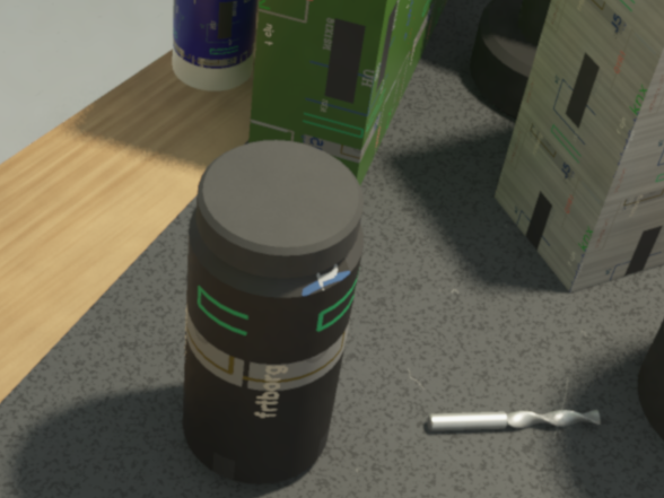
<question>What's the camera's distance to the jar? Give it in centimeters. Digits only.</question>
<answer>43.6</answer>
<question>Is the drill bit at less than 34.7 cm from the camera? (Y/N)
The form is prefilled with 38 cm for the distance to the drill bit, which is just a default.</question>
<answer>N</answer>
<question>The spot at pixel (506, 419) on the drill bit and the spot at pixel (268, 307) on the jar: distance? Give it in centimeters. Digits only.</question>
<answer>16.1</answer>
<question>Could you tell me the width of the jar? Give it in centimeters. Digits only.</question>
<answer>6.1</answer>
